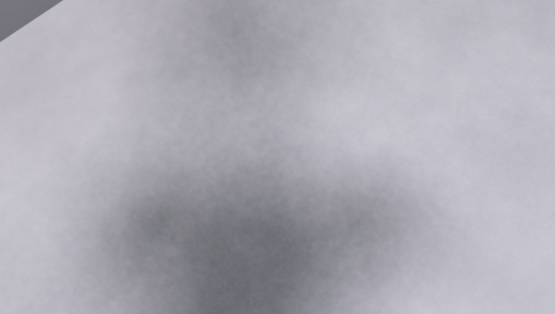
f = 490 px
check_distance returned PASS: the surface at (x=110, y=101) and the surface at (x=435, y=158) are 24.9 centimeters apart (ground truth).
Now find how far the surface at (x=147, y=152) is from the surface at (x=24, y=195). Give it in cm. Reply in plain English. I get 9.7 centimeters.
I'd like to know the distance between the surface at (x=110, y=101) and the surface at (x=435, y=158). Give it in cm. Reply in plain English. I get 24.9 centimeters.
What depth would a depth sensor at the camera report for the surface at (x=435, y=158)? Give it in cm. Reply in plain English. The camera is 33.4 centimeters from the surface at (x=435, y=158).
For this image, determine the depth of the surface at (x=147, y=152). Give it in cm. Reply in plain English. 36.8 centimeters from the camera.
